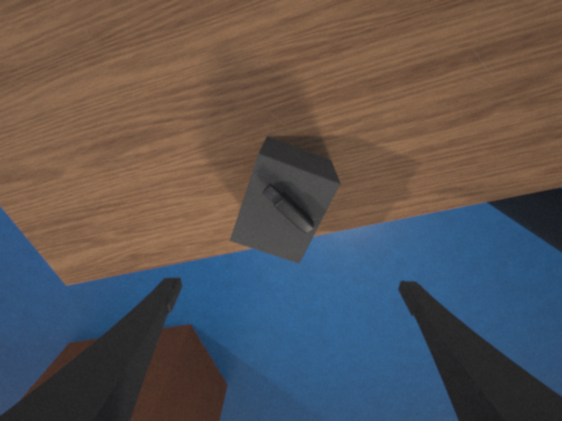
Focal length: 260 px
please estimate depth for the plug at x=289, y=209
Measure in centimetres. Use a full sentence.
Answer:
The distance from the camera to the plug at x=289, y=209 is 18.3cm.
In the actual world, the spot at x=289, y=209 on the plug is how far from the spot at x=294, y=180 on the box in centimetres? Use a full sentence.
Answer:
The distance from the spot at x=289, y=209 on the plug to the spot at x=294, y=180 on the box is 2.1cm.
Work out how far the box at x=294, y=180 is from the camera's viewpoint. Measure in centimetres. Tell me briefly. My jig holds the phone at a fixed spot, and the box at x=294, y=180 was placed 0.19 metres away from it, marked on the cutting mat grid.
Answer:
The box at x=294, y=180 is at a depth of 19cm.
